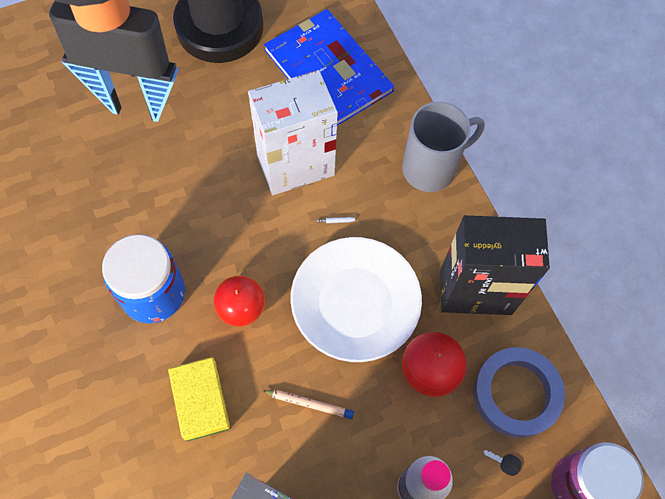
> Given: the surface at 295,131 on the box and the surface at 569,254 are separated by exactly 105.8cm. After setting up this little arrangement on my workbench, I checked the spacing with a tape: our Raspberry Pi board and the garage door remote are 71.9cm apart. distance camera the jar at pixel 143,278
91cm.
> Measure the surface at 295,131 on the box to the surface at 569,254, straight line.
105.8cm.
